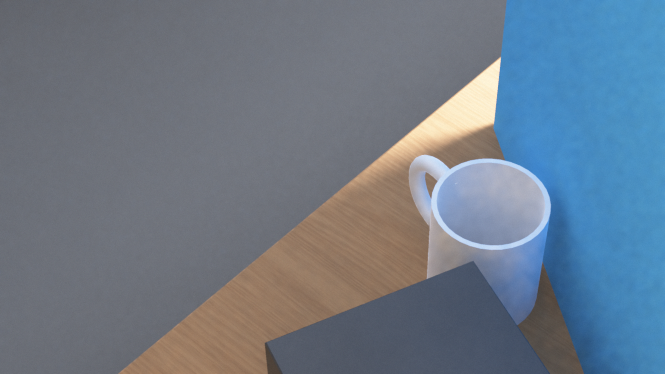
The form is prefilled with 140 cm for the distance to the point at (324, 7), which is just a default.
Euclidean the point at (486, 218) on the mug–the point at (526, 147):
5.1 cm
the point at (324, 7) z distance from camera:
190.8 cm
